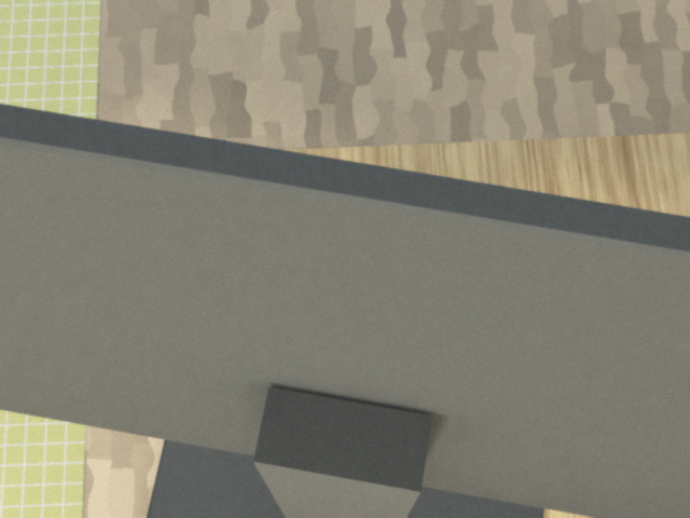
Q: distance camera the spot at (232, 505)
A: approx. 614 mm
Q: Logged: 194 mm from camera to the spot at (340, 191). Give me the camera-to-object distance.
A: 194 mm
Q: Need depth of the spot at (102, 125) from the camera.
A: approx. 198 mm
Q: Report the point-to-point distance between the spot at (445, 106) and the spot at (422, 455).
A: approx. 387 mm
